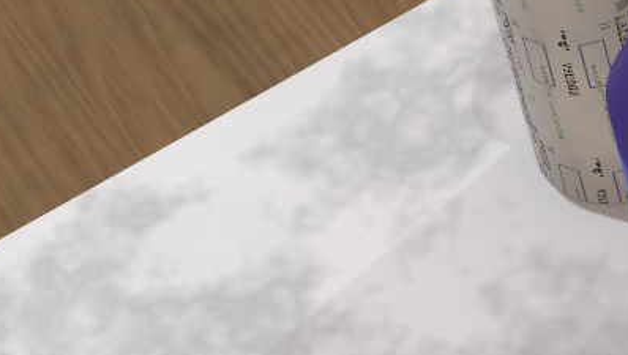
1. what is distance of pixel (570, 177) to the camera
1.56 m.
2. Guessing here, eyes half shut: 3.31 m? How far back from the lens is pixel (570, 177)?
1.56 m.
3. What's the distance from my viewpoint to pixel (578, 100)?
1.53 m.
